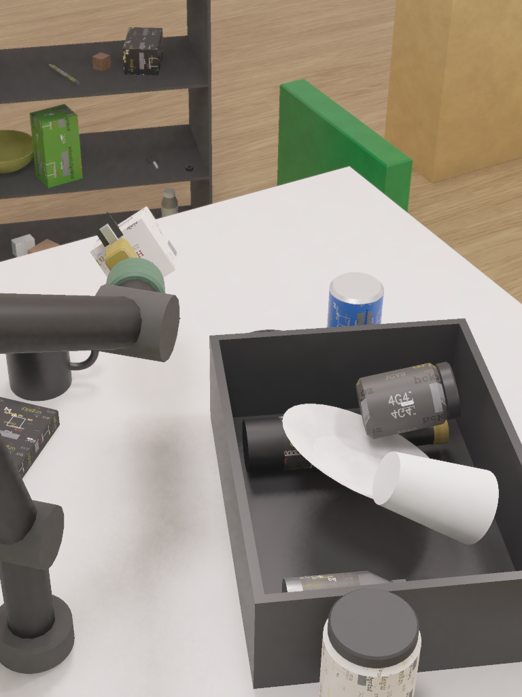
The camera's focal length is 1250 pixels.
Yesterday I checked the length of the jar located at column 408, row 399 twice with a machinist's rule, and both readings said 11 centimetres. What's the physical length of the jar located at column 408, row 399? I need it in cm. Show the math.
Real span = 11.0 cm, as given
So the length is 11.0 cm.
